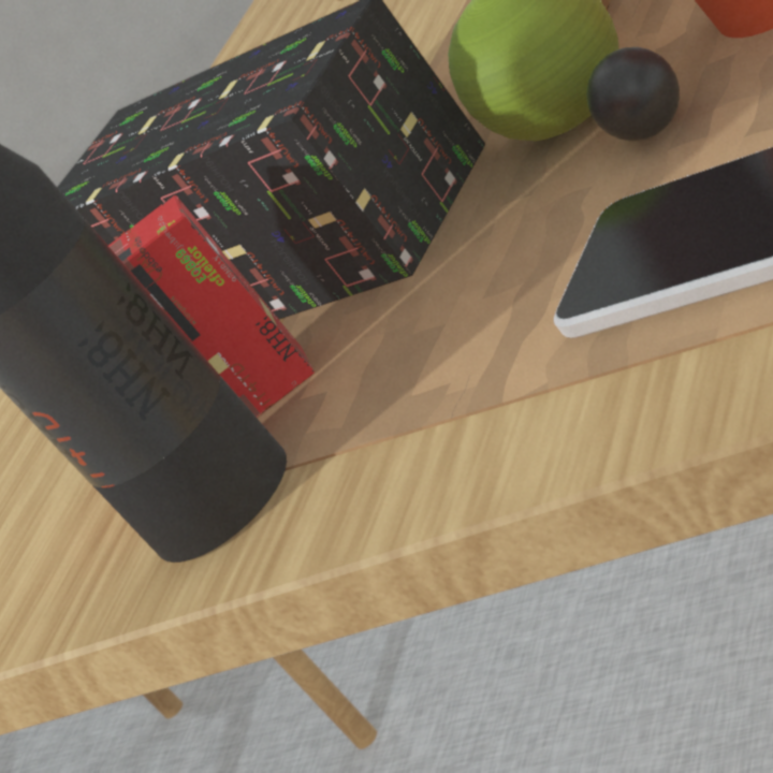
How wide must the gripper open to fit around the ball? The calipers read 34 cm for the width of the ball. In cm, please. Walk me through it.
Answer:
34 cm can't be right, so I'll go by the picture.
Depth ≈ 70.2 cm
Edge pixels: (586, 94), (679, 94)
Span in pixels = 679 − 586 = 93 px
Focal length ≈ 1890 px
Actual span = depth × span in pixels / focal length = 70.2 × 93 / 1890 = 3.5 cm
